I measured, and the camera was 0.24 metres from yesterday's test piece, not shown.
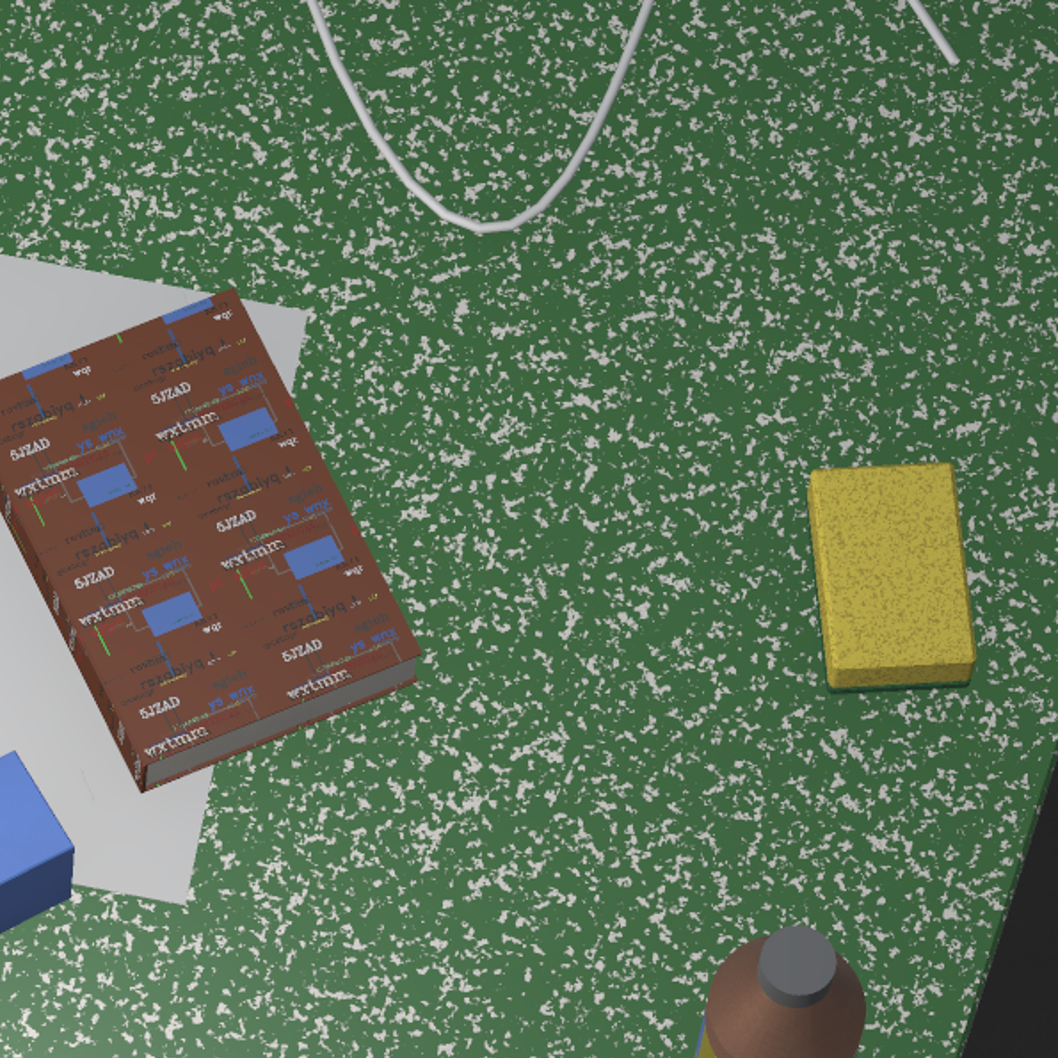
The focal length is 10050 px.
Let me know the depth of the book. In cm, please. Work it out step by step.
True size ≈ 18.8 cm
Edge pixels: (91, 343), (286, 733)
Size in the image = sqrt((286 - 91)^2 + (733 - 343)^2) = 436 px
Distance from the camera = focal length * true size / size in the image = 10050 * 18.8 / 436 = 433.3 cm
